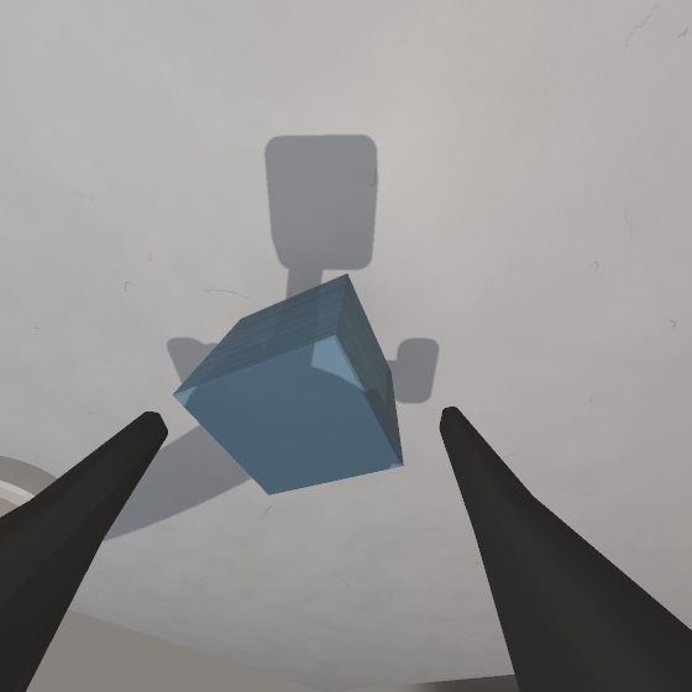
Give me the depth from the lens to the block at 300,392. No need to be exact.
4 inches
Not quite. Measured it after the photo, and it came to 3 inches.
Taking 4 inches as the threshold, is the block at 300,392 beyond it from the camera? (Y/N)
N
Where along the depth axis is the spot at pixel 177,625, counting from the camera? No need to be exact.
15 inches
